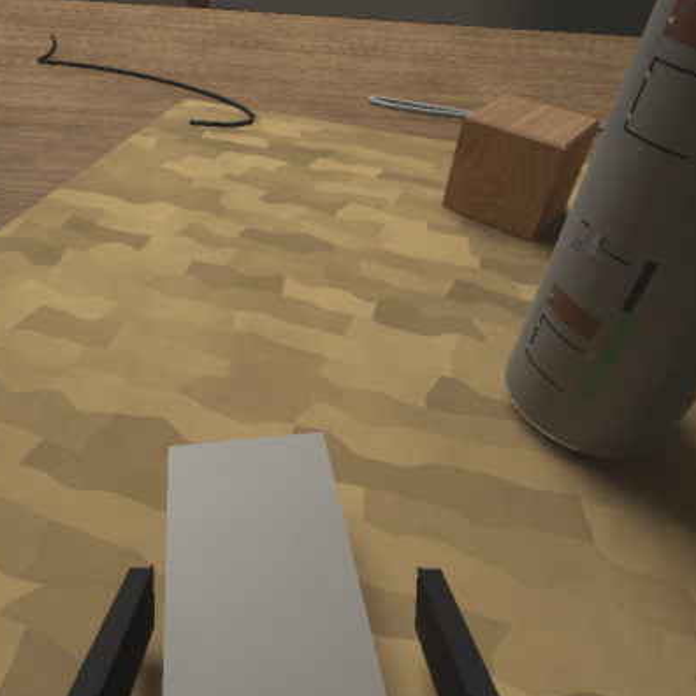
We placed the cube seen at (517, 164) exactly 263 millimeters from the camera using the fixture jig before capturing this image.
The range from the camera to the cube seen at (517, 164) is 263 millimeters.
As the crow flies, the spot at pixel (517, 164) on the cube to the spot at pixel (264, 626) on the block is 230 millimeters.
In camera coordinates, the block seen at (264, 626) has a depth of 106 millimeters.
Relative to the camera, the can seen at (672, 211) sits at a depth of 129 millimeters.
